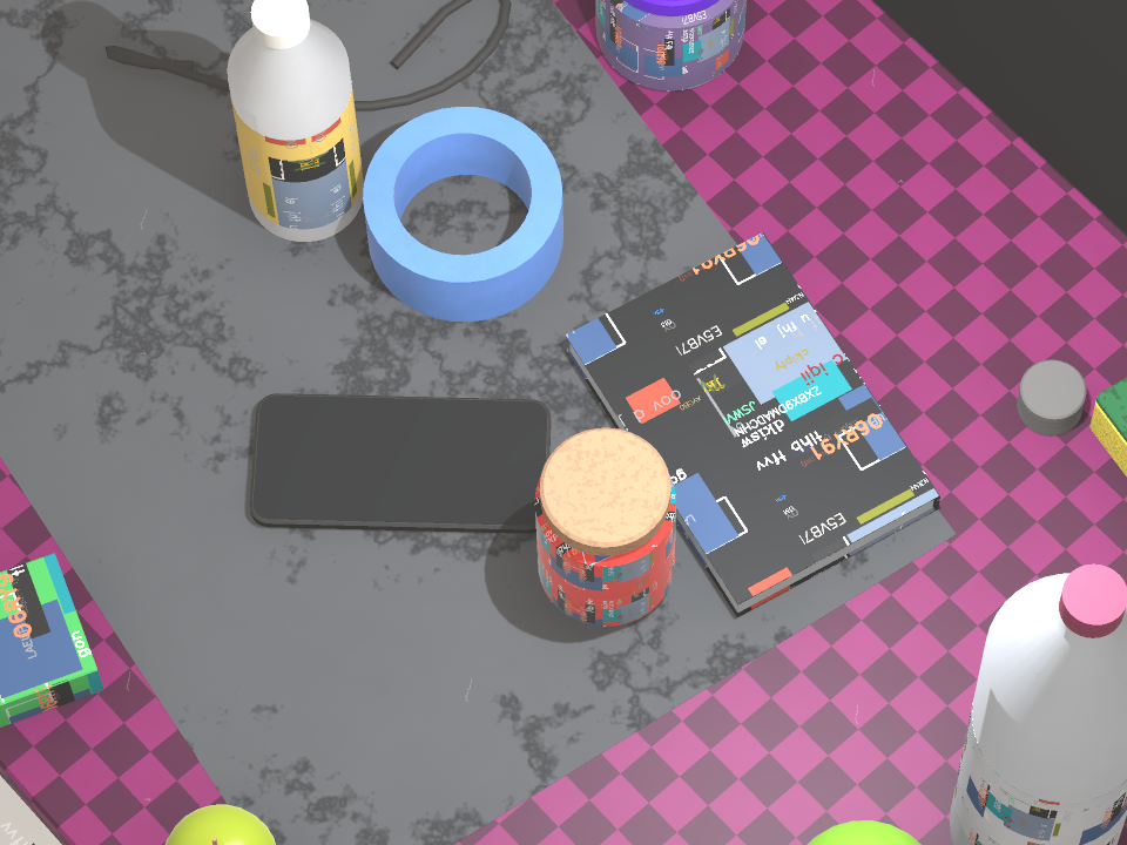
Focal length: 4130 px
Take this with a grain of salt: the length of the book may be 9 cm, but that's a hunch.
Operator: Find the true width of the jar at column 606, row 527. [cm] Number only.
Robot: 7
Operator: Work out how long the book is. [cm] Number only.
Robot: 19
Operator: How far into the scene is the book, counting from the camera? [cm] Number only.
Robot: 223
